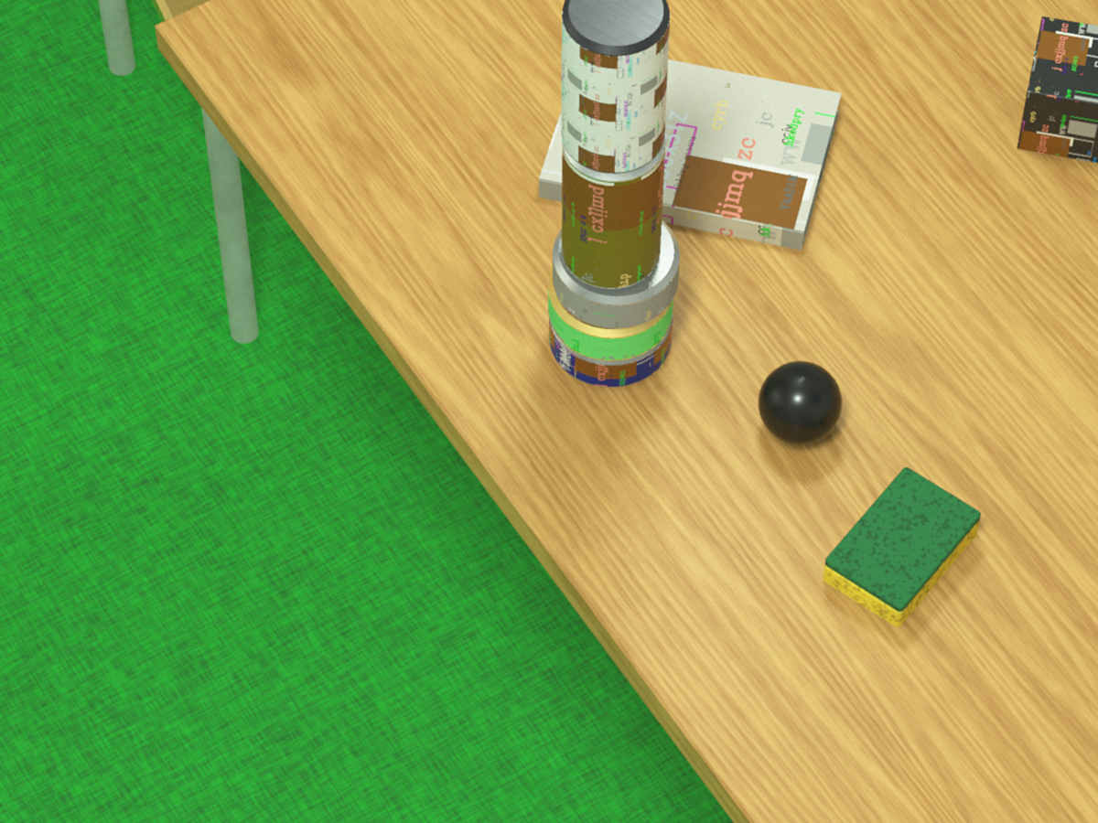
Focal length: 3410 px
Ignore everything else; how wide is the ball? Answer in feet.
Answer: 0.2 feet
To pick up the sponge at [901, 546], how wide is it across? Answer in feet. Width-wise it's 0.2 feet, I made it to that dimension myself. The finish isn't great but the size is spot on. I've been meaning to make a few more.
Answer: 0.2 feet
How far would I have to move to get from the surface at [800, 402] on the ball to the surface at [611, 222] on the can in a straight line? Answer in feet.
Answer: 0.6 feet
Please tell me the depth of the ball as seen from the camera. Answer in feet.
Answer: 7 feet
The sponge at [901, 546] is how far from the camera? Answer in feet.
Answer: 6.9 feet
